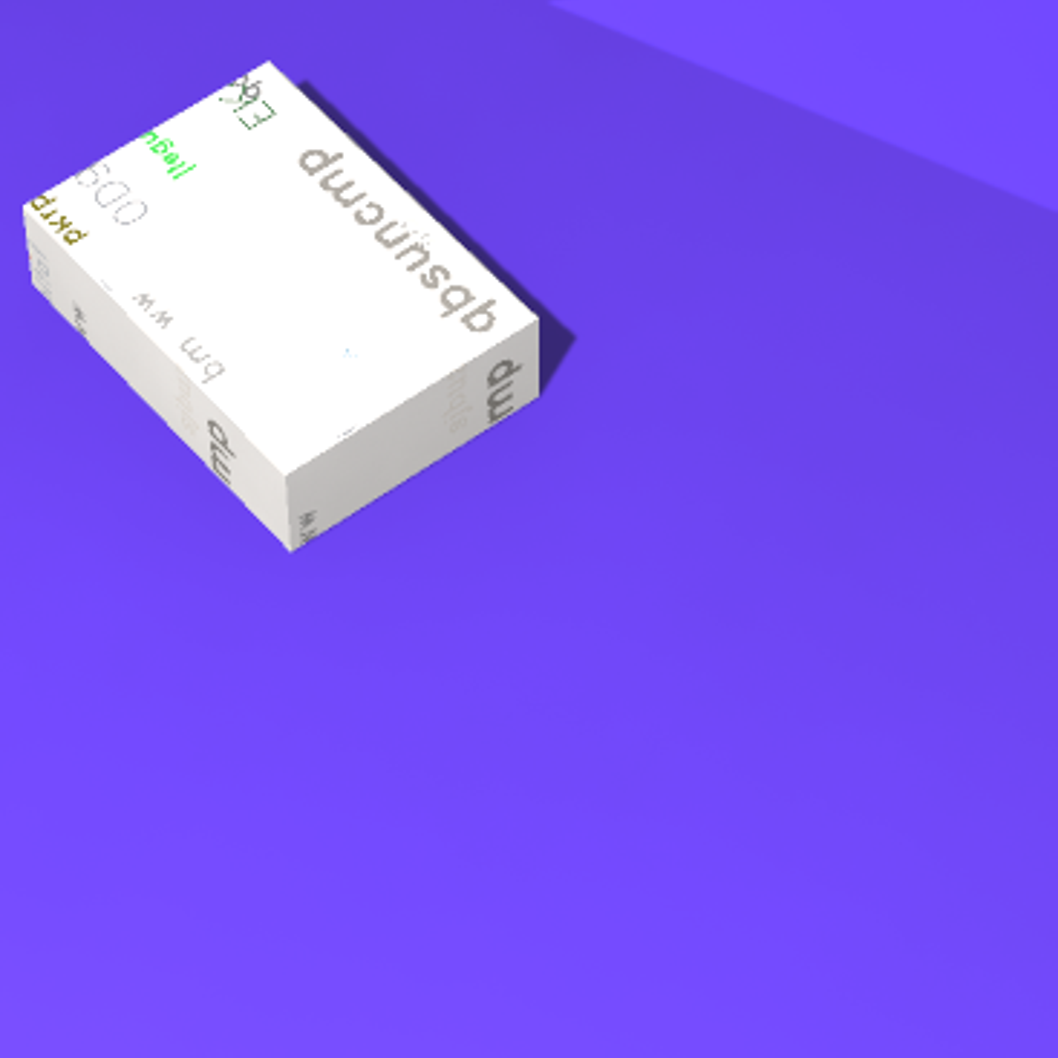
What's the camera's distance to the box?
106.3 centimetres

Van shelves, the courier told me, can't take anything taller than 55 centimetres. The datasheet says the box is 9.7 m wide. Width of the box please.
9.7 m can't be right. It looks like about 9.7 centimetres.

